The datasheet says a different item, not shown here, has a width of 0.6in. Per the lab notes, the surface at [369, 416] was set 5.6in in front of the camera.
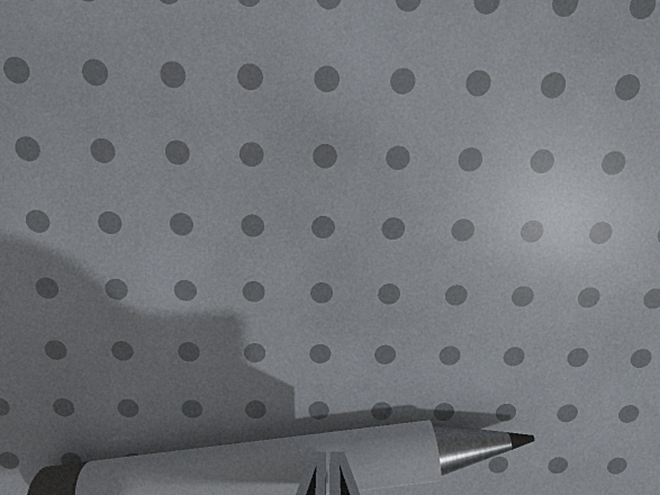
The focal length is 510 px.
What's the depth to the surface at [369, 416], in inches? 5.6in
